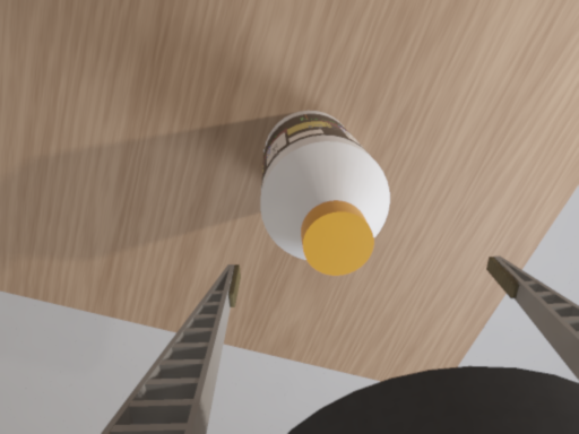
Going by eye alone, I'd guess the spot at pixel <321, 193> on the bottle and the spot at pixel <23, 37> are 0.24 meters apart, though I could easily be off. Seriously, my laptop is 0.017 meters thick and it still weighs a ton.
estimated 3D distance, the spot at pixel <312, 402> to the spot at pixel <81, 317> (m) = 0.95
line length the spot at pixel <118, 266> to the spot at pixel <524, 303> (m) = 0.29
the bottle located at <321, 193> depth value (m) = 0.17
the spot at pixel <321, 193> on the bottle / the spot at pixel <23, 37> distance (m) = 0.23
